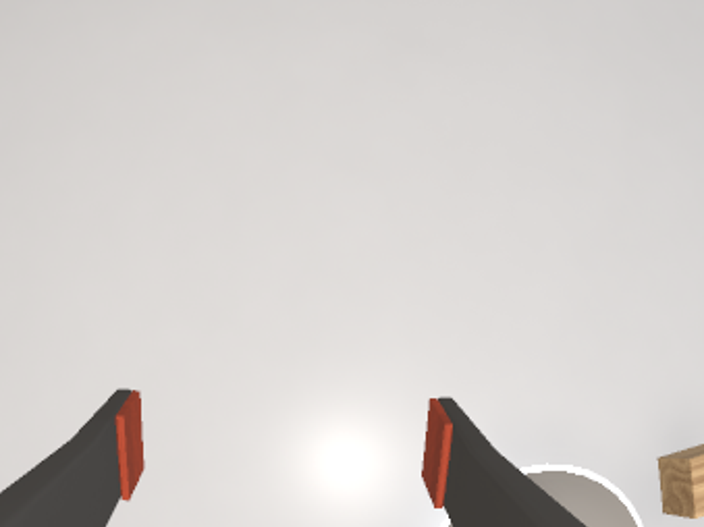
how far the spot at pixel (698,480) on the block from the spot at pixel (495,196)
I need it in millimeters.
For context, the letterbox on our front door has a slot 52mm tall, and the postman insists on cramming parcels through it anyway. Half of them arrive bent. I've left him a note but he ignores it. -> 188 mm.
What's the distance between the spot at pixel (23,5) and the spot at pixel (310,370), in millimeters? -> 286 mm.
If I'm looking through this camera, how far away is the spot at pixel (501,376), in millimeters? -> 315 mm.
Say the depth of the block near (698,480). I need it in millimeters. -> 280 mm.
